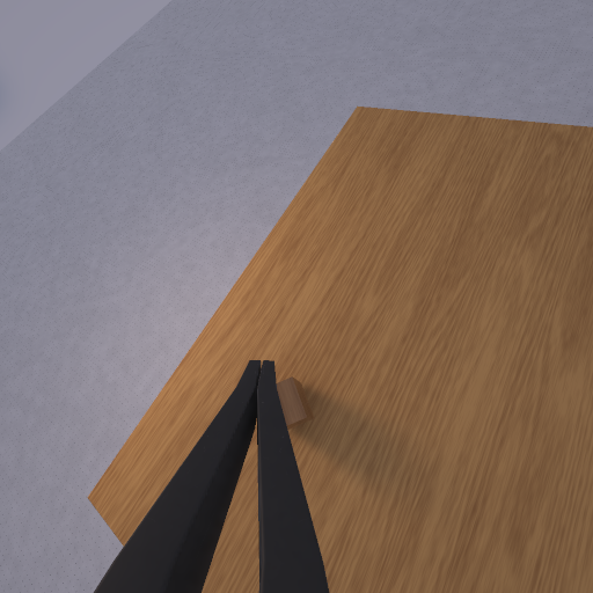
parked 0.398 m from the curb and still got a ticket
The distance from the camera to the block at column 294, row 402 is 0.324 m.
